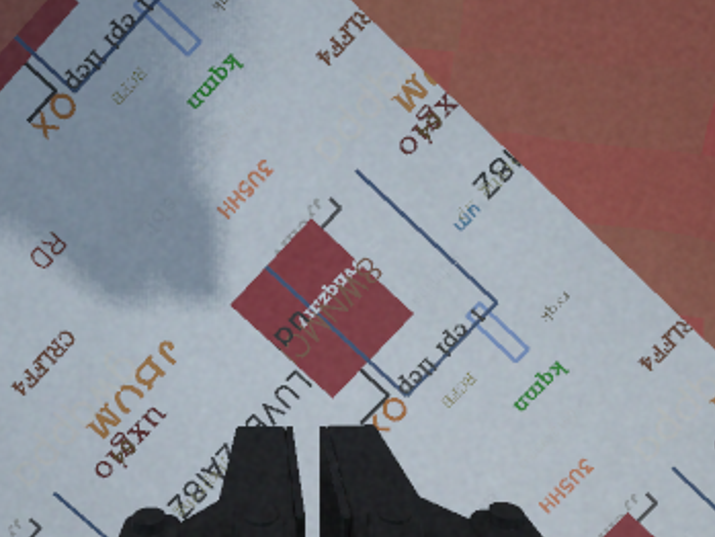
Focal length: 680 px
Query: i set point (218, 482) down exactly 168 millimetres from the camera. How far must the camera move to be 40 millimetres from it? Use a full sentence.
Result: That comes to 128 millimetres.
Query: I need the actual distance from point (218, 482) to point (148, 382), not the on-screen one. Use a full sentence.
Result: The vector from point (218, 482) to point (148, 382) has a length of 30 millimetres.
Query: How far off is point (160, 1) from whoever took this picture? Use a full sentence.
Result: The scene depth at point (160, 1) is 146 millimetres.
